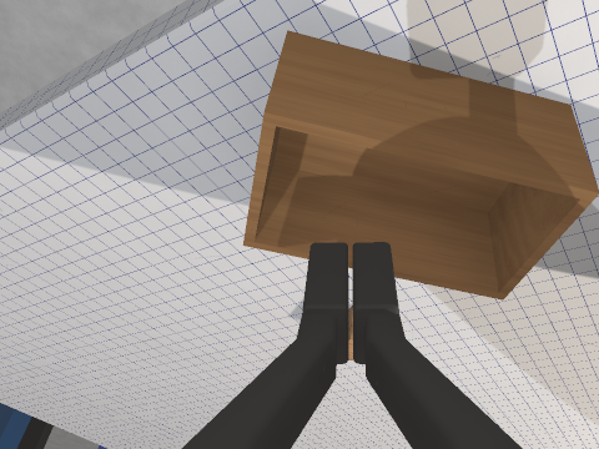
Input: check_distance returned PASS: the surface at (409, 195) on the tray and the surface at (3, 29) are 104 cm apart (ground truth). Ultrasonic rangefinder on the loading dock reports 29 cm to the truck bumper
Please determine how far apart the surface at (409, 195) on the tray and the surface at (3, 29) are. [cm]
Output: In the real scene, the surface at (409, 195) on the tray and the surface at (3, 29) are separated by 104 centimetres, point to point.
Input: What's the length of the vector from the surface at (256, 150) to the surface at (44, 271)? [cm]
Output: Taking depth into account, the surface at (256, 150) and the surface at (44, 271) are 14.3 centimetres apart.
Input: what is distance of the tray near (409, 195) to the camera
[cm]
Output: Relative to the camera, the tray near (409, 195) sits at a depth of 19 centimetres.
